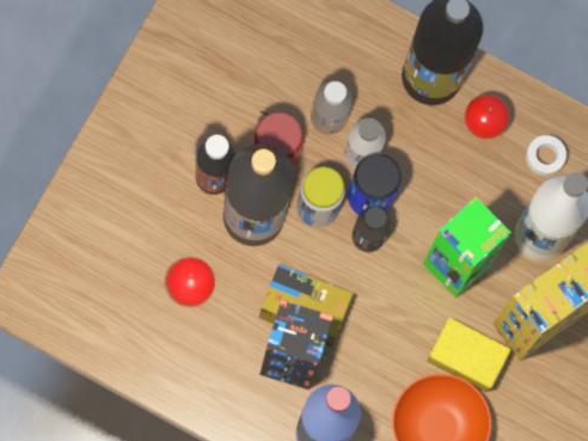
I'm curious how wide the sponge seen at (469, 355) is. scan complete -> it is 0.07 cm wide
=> 0.07 cm can't be right. It looks like about 0.07 metres.
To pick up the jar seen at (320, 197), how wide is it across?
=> 0.06 metres
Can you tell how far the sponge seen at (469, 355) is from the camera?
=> 3.51 metres
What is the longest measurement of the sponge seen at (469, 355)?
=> 0.1 metres
